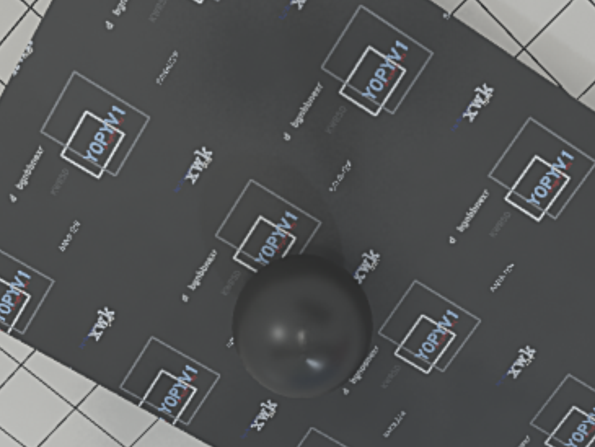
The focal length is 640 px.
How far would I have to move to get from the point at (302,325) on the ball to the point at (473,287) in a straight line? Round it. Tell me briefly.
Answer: Somewhere around 7 cm.
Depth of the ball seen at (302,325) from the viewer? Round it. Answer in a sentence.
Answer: The camera is 16 cm from the ball seen at (302,325).
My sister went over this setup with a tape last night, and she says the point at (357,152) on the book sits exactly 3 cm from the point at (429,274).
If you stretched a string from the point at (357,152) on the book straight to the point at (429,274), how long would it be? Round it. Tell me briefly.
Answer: Straight line: 3 cm.
